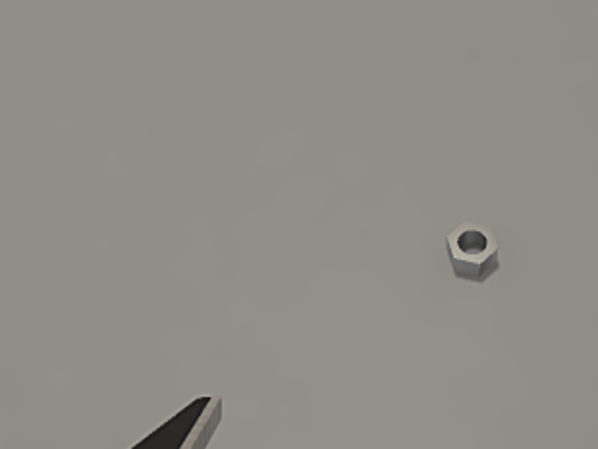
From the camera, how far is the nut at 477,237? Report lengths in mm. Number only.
264
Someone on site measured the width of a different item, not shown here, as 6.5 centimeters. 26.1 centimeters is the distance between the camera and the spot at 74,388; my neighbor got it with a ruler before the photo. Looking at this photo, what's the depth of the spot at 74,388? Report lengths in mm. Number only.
261
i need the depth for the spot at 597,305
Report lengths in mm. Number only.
245
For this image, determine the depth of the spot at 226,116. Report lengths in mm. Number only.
324
